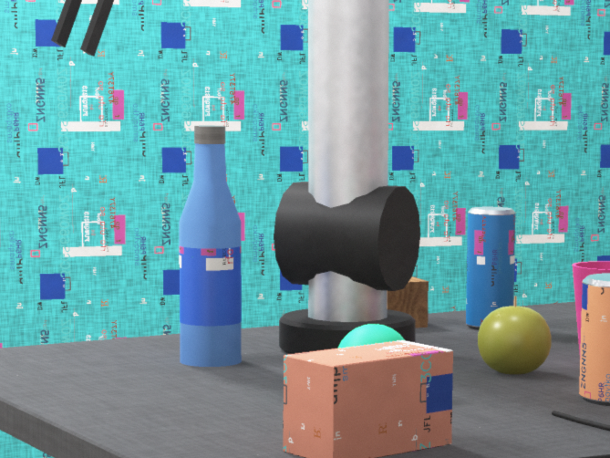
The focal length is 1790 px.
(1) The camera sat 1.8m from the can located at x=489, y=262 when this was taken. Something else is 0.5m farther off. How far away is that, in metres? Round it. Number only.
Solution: 2.3
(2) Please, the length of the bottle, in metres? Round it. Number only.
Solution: 0.2
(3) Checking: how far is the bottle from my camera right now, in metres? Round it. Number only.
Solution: 1.6
